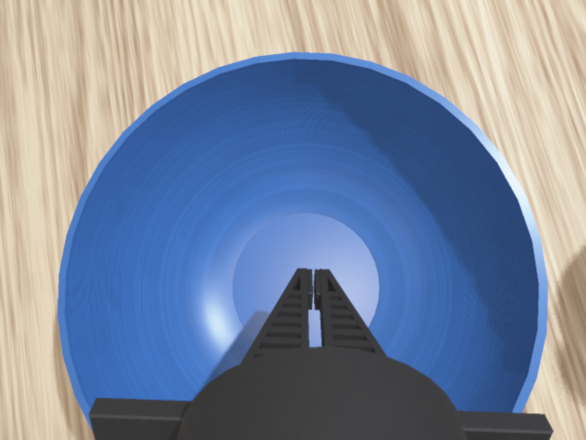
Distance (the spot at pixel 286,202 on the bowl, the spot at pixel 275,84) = 6.3 centimeters.
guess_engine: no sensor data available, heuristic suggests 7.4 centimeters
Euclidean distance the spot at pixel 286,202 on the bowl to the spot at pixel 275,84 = 6.3 centimeters.
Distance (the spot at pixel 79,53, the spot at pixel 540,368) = 30.1 centimeters.
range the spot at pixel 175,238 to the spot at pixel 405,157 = 11.6 centimeters.
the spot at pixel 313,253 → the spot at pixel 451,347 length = 7.8 centimeters.
